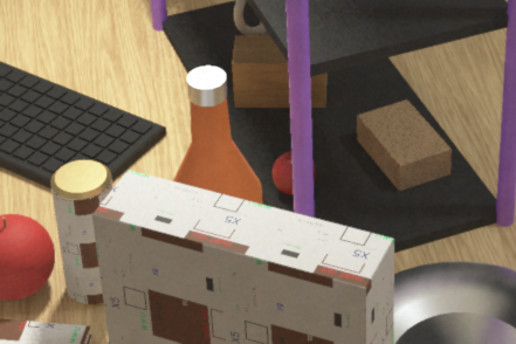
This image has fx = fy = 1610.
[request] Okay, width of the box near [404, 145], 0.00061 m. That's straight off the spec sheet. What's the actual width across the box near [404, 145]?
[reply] About 0.06 m, going by the photo. Is 0.00061 m a typo?
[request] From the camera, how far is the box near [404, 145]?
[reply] 1.59 m.
